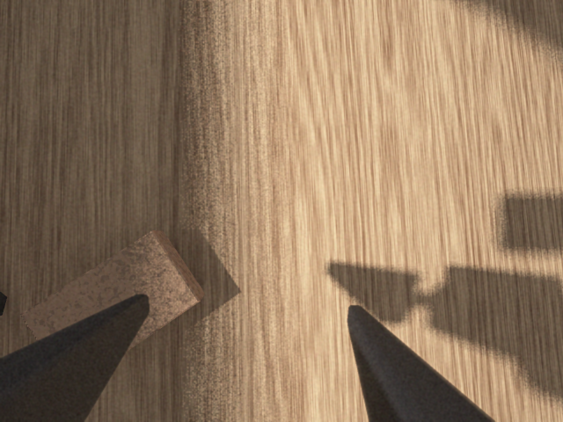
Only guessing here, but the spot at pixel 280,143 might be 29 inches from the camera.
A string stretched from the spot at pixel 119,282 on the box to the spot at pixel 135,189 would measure 2 inches.
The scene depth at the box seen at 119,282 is 6 inches.
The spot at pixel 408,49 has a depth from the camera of 8 inches.
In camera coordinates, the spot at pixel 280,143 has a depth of 7 inches.
